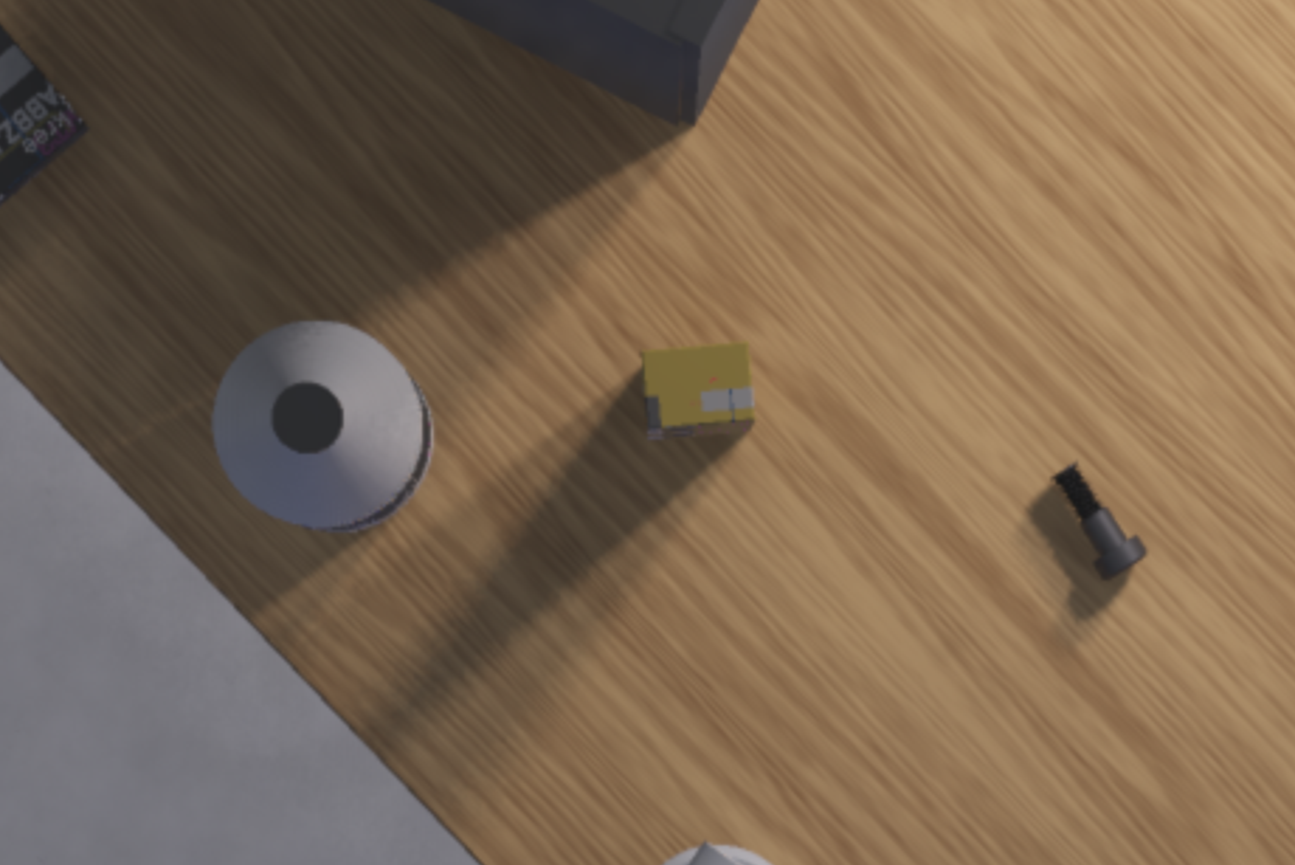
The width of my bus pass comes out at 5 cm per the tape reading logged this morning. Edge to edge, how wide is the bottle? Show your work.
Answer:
Distance ≈ 322.5 cm
Opposite edges: (215, 426), (432, 426)
Span in the image = 432 - 215 = 217 px
Focal length ≈ 7520 px
Physical span = distance × span in the image / focal length = 322.5 × 217 / 7520 = 9.3 cm
